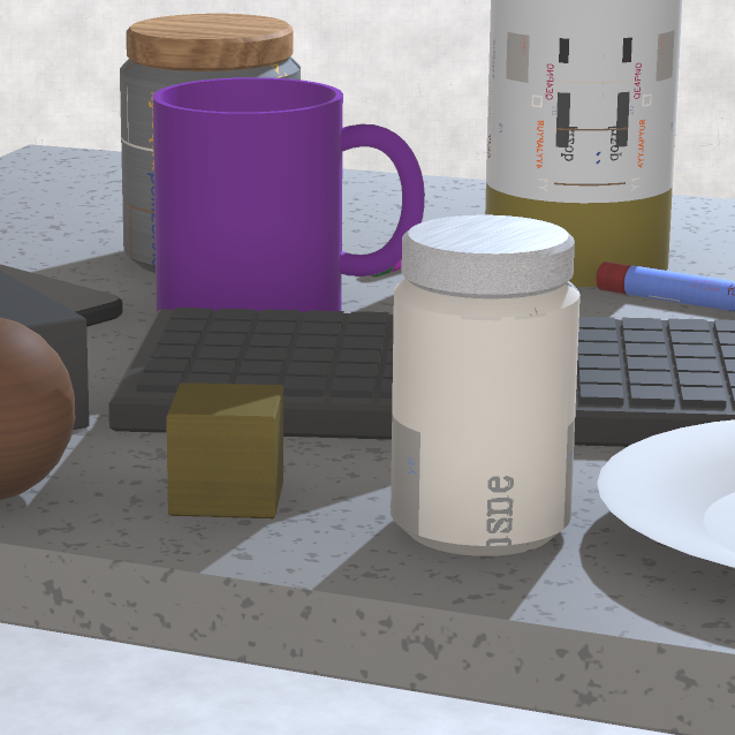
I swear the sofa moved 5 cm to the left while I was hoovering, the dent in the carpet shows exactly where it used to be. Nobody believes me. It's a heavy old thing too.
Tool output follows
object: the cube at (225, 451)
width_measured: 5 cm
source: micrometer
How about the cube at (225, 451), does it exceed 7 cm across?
No
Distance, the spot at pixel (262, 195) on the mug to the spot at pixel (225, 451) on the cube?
I get 28 cm.
